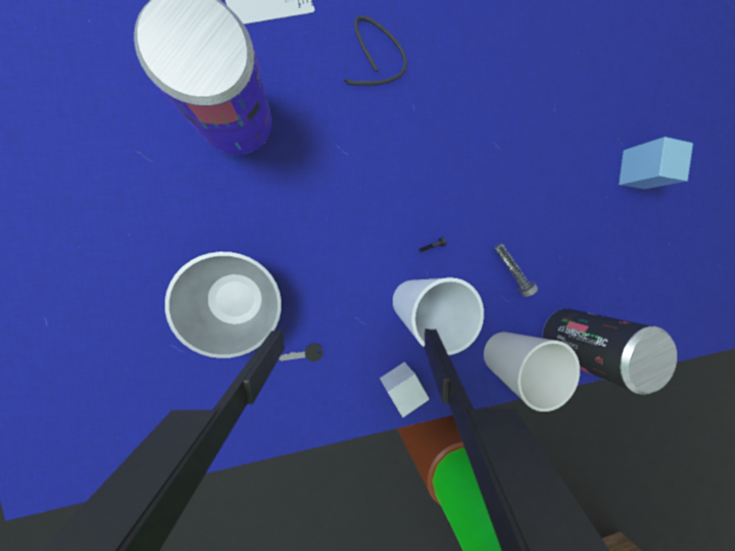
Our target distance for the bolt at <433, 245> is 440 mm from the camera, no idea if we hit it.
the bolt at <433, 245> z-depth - 344 mm
